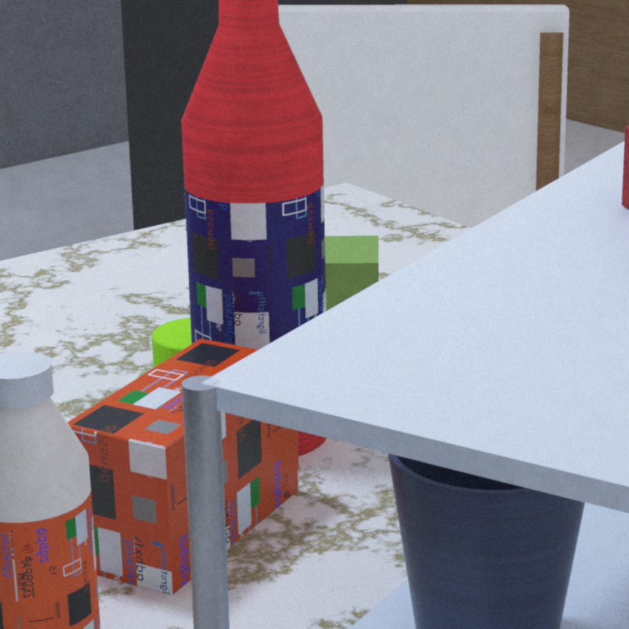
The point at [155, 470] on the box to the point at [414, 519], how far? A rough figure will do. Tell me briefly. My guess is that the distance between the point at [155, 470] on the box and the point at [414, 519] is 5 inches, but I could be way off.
Estimated: 6 inches.
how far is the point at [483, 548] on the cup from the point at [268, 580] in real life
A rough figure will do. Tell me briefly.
Around 6 inches.
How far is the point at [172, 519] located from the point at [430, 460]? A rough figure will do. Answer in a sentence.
The distance is about 10 inches.
